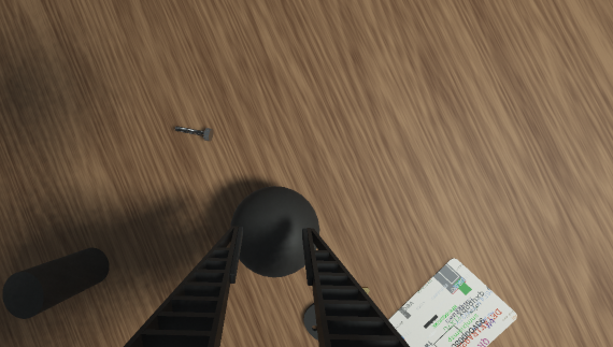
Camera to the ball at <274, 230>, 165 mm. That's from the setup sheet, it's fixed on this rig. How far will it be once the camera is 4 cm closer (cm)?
12.5
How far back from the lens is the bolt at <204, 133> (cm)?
20.7
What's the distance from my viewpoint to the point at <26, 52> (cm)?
22
